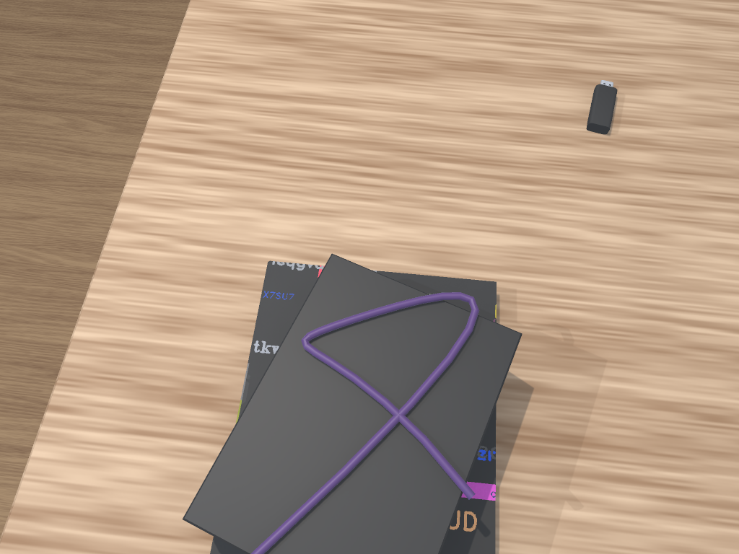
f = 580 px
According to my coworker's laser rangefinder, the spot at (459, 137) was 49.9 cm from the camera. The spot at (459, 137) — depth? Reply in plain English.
No need to estimate: it's 49.9 cm.
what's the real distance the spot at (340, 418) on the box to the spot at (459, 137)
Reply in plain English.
Straight line: 27.9 cm.
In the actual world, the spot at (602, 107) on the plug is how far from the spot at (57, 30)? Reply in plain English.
199.3 cm
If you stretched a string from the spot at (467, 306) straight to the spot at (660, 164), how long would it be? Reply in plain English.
Straight line: 22.3 cm.
